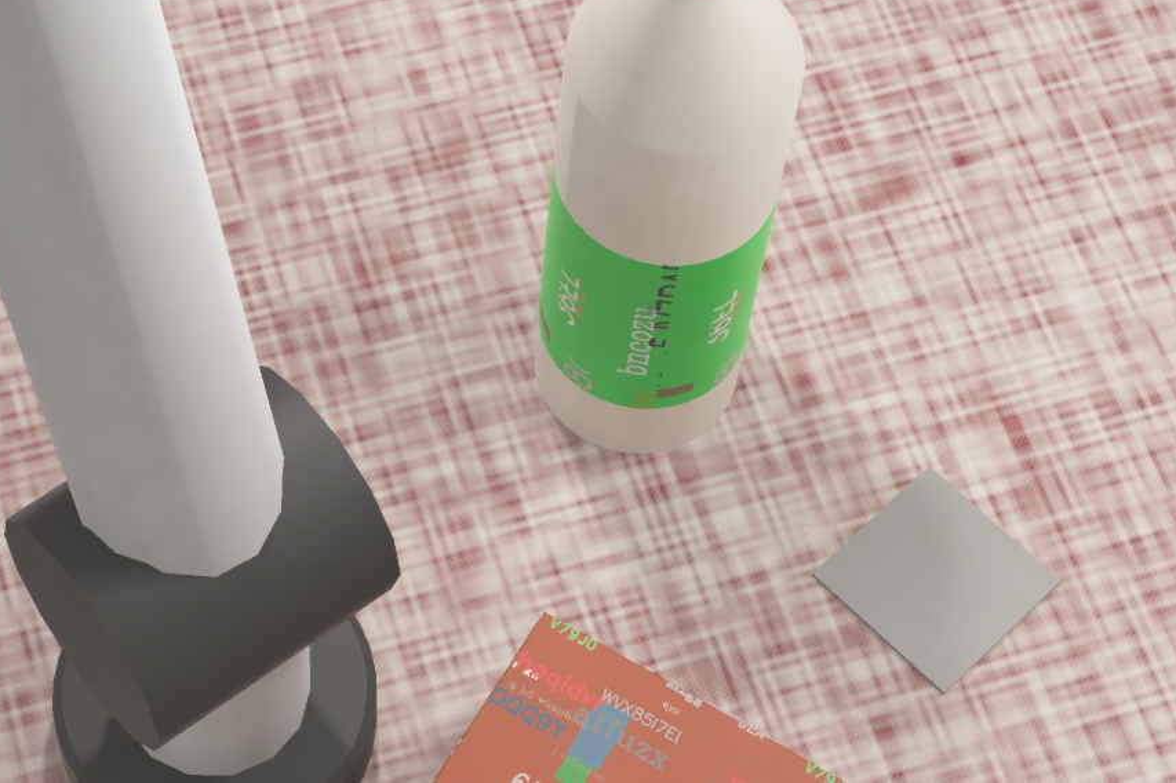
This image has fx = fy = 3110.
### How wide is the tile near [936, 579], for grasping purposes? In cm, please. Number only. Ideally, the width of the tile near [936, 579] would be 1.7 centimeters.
7.2

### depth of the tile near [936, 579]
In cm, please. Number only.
128.5

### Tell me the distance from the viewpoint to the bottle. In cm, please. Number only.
113.3

